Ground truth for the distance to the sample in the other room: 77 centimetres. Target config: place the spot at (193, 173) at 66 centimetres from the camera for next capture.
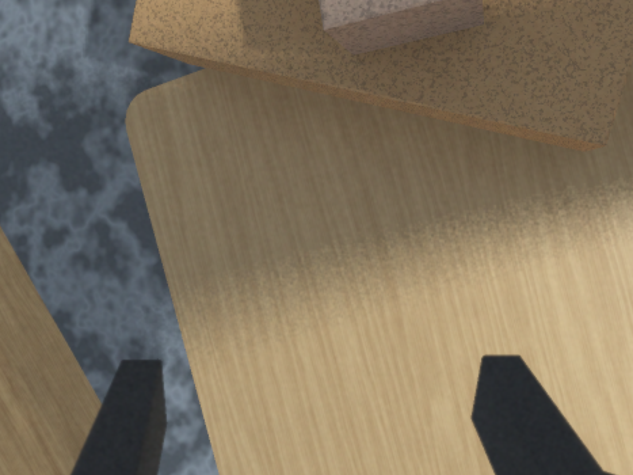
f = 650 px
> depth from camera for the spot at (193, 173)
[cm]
32
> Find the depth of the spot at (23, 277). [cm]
119
